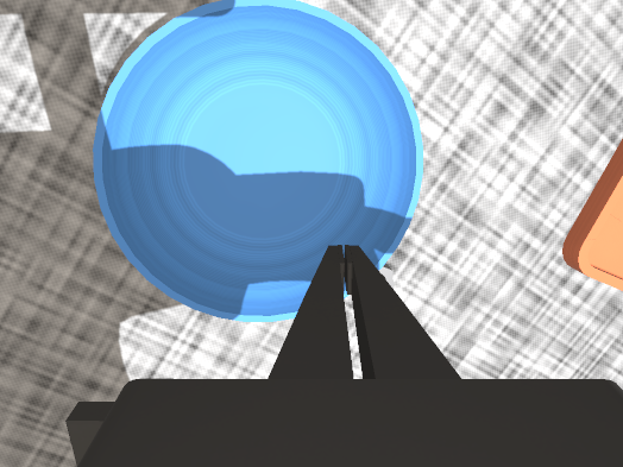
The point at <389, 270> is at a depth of 0.215 m.
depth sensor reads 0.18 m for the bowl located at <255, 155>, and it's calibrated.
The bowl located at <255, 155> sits 0.18 m from the camera.
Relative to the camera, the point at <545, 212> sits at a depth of 0.217 m.
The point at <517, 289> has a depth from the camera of 0.228 m.
